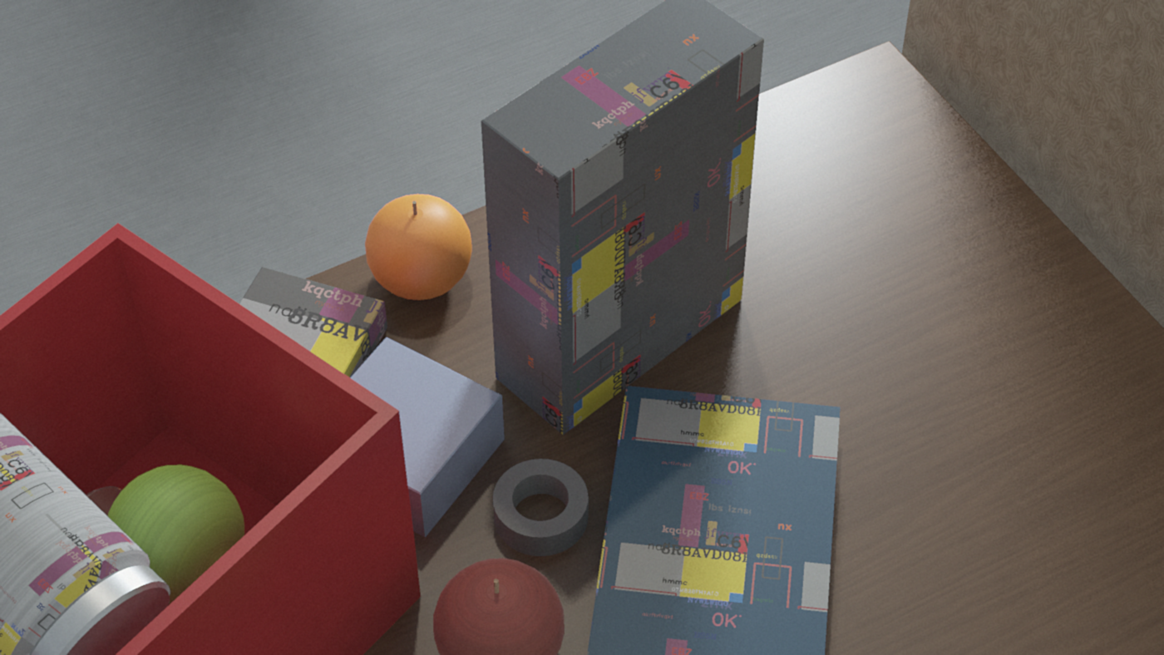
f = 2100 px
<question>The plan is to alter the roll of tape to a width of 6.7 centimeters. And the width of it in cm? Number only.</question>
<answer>5.3</answer>
